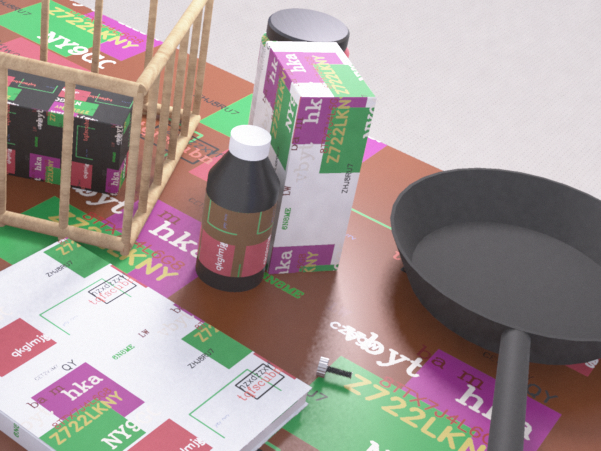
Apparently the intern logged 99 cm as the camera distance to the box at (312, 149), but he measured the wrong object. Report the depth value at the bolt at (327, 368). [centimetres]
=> 76.6
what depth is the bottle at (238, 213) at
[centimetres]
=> 79.3
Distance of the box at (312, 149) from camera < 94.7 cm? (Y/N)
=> Y
